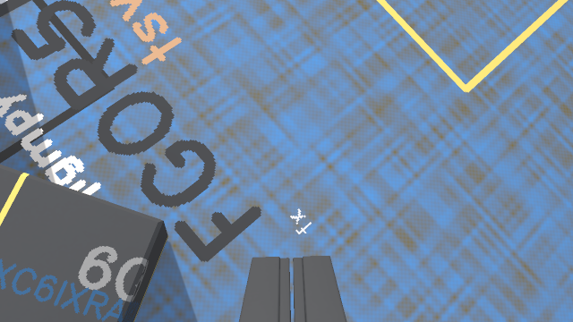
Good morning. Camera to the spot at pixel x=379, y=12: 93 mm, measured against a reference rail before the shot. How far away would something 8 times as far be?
744 mm
